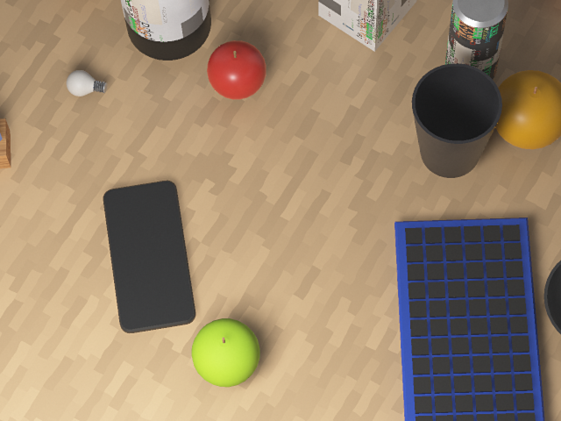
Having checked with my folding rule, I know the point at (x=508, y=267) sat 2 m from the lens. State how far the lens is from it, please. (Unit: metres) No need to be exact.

That's 2 m.

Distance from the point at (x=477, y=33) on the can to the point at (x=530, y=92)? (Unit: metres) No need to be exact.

0.1 m

